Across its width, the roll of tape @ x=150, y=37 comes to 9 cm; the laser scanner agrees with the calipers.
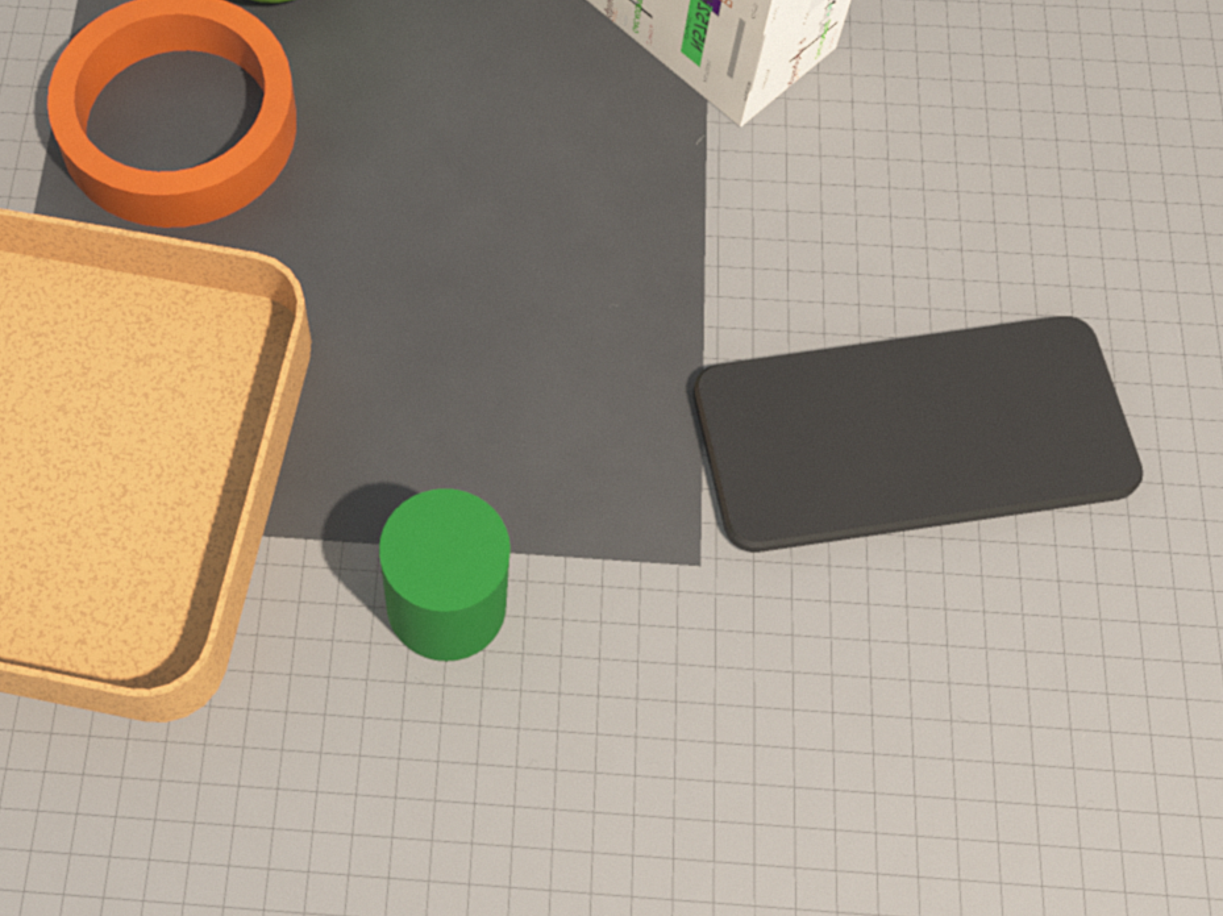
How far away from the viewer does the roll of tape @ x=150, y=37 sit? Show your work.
Physical span = 9.0 cm (given)
Edge pixels: (60, 148), (289, 72)
Span in pixels = √((289 - 60)² + (148 - 72)²) = 241 px
Focal length ≈ 1740 px
Distance = focal length × physical span / span in pixels = 1740 × 9.0 / 241 = 65.0 cm
